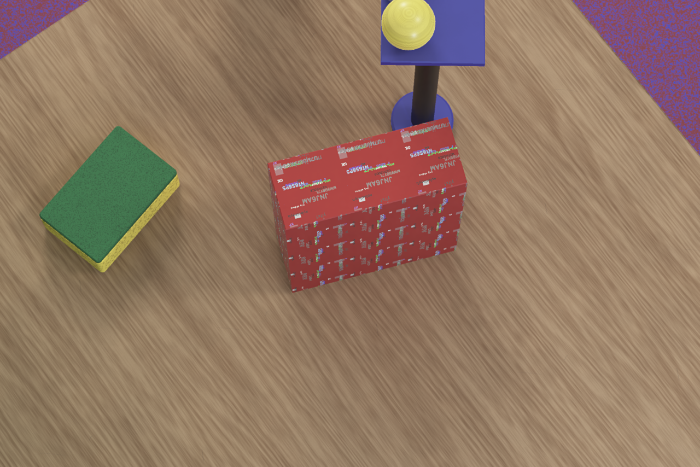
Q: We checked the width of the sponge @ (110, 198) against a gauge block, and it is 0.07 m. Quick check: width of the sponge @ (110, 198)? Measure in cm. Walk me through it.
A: Actual size = 7.0 cm (your figure)
So the width is 7.0 cm.
